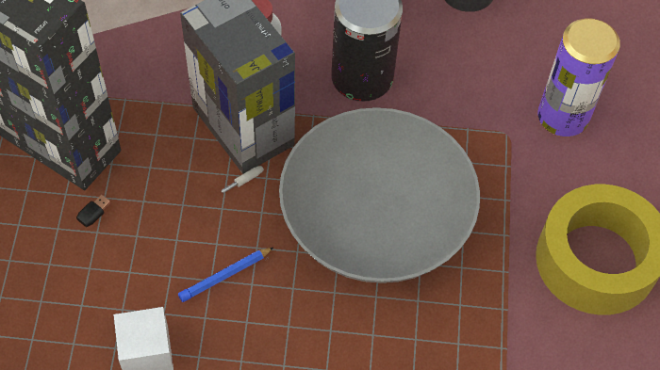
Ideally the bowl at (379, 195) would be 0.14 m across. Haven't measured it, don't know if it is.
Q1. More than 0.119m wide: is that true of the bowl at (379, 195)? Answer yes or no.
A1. Yes

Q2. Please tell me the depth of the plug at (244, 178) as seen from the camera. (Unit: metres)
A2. 1.161m

